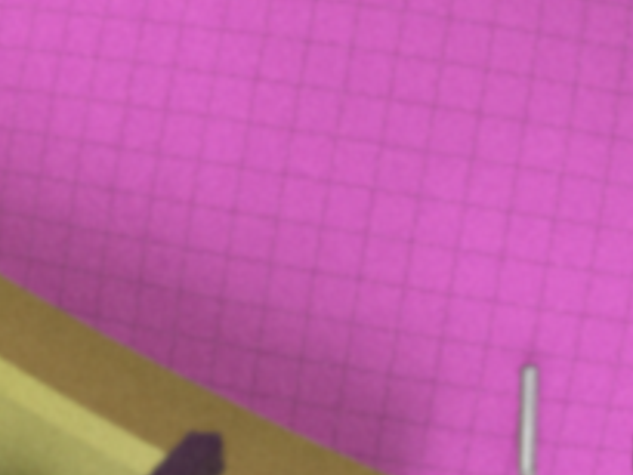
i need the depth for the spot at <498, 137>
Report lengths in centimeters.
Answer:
21.3
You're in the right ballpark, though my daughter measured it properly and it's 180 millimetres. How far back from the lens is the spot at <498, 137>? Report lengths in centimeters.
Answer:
18
